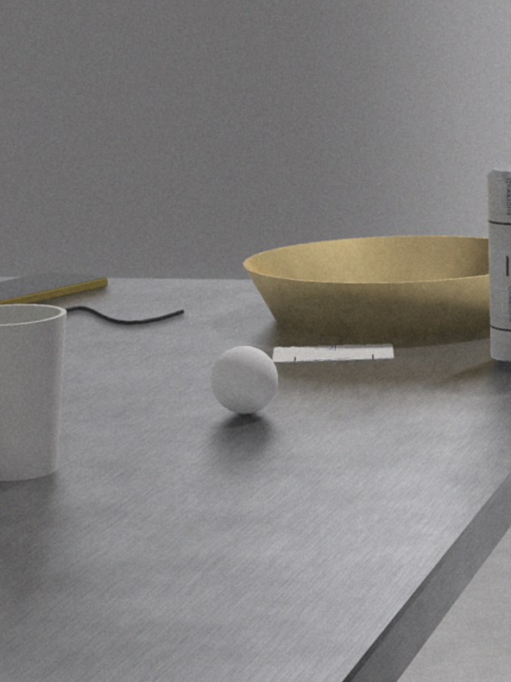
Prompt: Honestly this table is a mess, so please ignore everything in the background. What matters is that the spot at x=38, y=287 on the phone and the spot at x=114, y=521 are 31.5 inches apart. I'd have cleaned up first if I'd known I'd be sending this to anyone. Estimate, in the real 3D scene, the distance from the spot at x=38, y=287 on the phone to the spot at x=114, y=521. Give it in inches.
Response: 31.5 inches

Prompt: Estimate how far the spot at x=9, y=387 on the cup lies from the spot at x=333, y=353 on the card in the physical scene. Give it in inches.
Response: 16.7 inches

